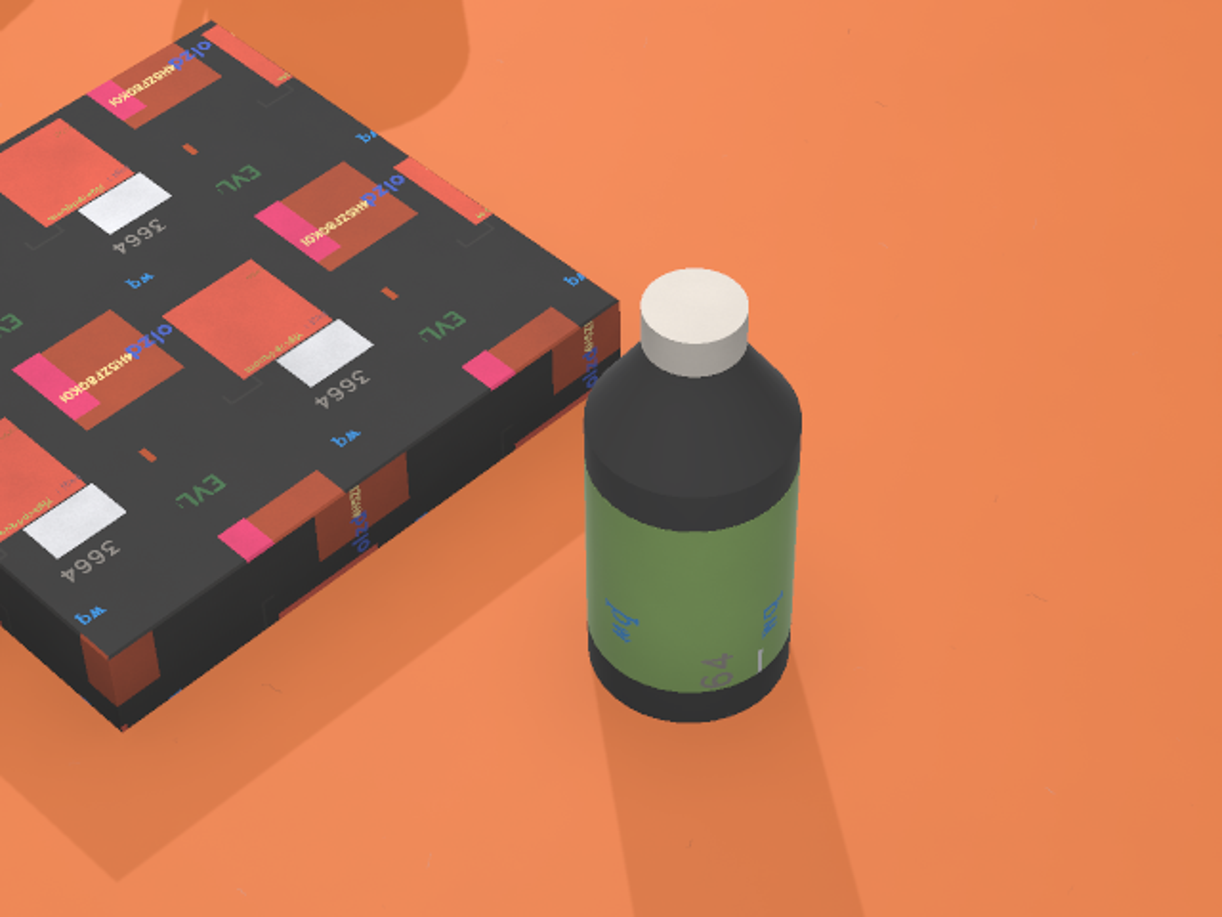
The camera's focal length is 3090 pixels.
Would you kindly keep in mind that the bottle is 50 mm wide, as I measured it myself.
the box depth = 815 mm.
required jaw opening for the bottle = 50 mm.
